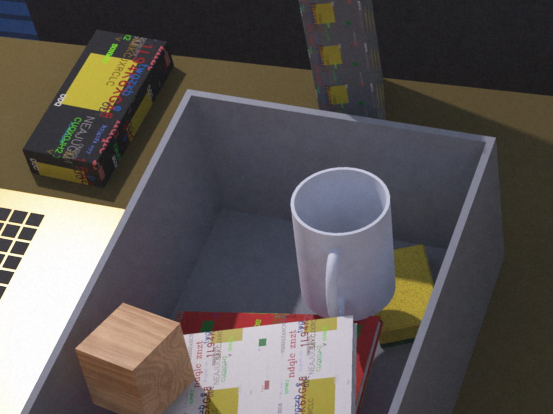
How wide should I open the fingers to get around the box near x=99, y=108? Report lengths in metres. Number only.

0.1

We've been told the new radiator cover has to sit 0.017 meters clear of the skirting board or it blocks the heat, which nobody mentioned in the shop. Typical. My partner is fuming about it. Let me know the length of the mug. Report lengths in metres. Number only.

0.14

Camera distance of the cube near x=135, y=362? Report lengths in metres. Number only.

1.35

